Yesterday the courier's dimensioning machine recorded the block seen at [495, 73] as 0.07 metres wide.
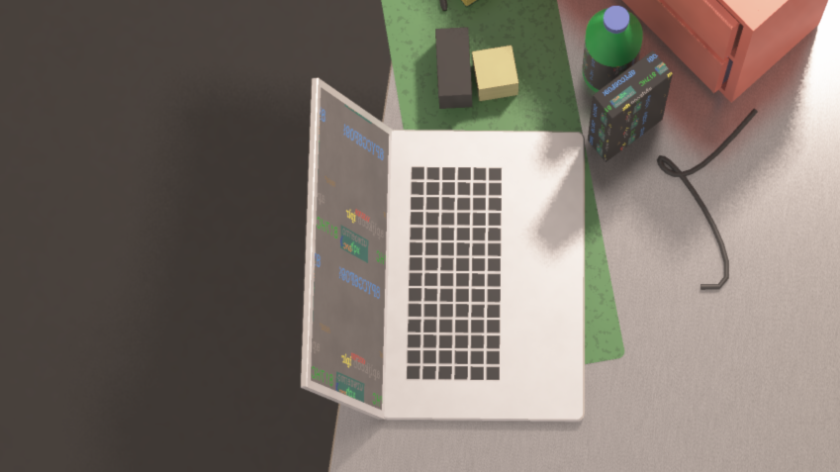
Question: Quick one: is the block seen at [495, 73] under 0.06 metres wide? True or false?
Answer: False.

